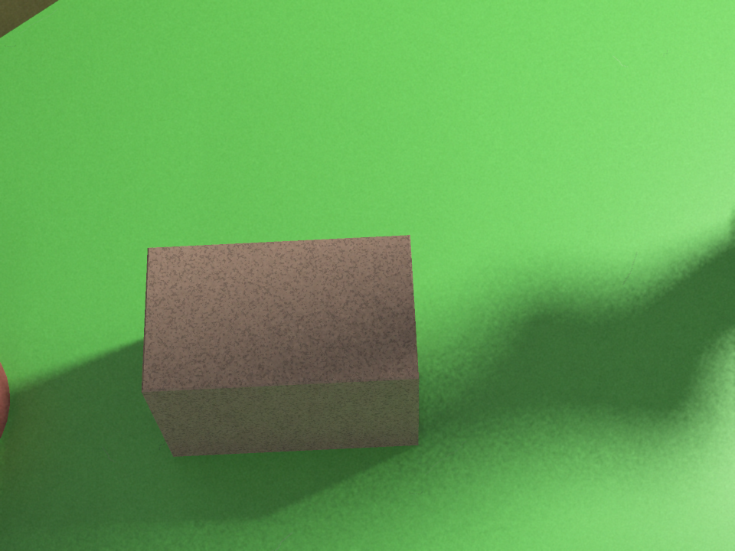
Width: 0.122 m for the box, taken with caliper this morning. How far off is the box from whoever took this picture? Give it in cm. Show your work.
True size ≈ 12.2 cm (from the question)
Endpoints: (143, 352), (416, 340)
Size in the image = √((416 - 143)² + (352 - 340)²) = 273 px
Focal length ≈ 1320 px
Depth = focal length × true size / size in the image = 1320 × 12.2 / 273 = 59.0 cm
